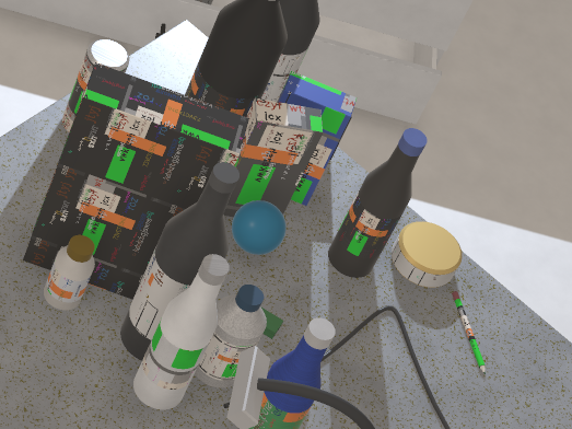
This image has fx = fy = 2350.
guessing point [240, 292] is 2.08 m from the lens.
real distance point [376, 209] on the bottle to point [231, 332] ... 0.27 m
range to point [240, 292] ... 2.65 m
